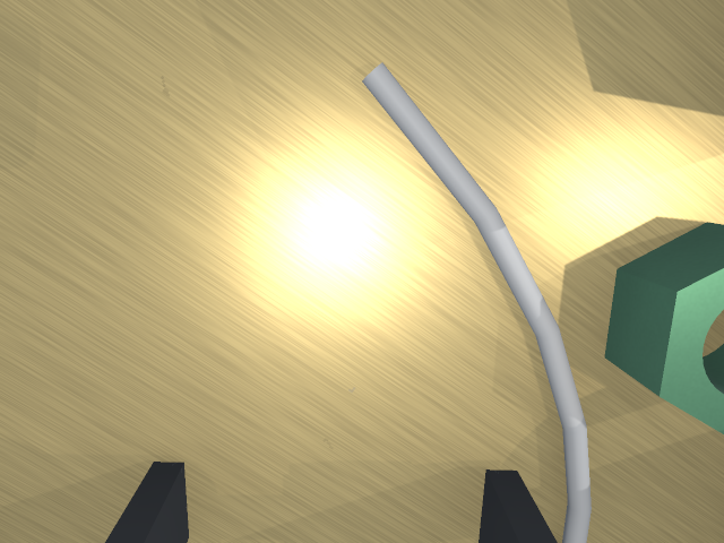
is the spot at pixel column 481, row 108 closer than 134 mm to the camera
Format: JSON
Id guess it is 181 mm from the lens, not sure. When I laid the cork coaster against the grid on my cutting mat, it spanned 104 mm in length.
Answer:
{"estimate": true}
